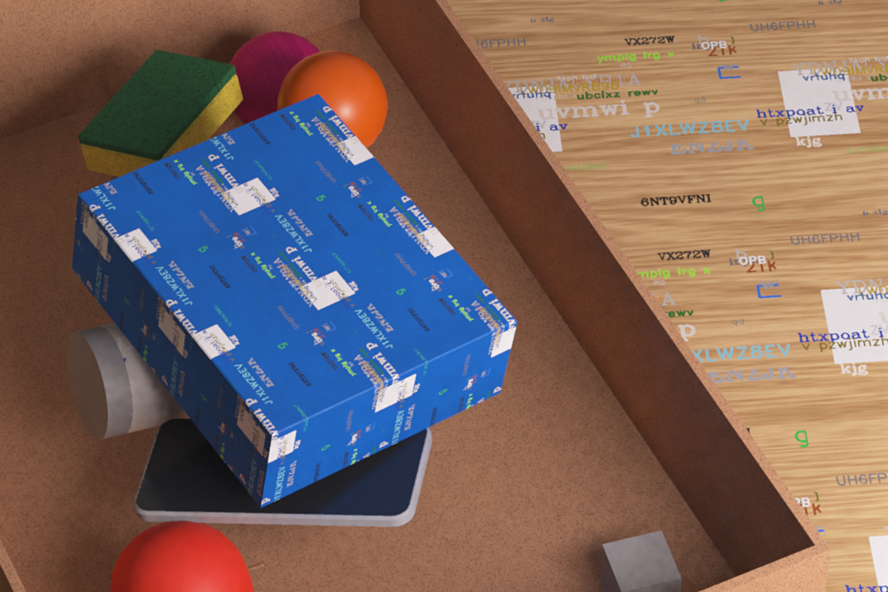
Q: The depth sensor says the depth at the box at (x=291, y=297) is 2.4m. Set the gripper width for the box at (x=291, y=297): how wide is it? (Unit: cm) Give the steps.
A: Depth = 240.0 cm (from the question)
Edge pixels: (168, 389), (409, 198)
Span in the image = √((409 - 168)² + (389 - 198)²) = 308 px
Focal length ≈ 3420 px
Actual span = depth × span in the image / focal length = 240.0 × 308 / 3420 = 21.6 cm
